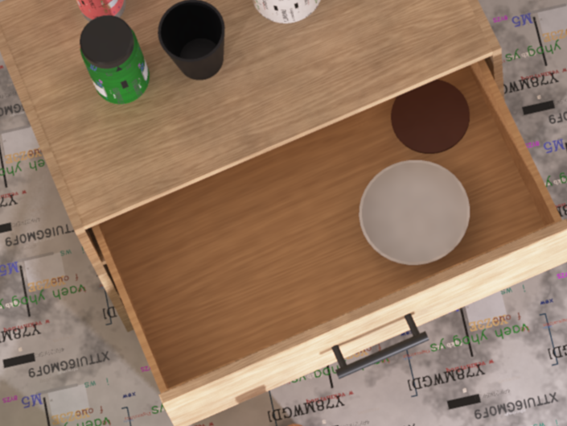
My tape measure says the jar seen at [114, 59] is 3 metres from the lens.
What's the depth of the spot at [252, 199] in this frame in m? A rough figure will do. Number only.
3.2

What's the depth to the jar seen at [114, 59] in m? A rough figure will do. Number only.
3

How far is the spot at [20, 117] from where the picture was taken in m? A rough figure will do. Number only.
3.5

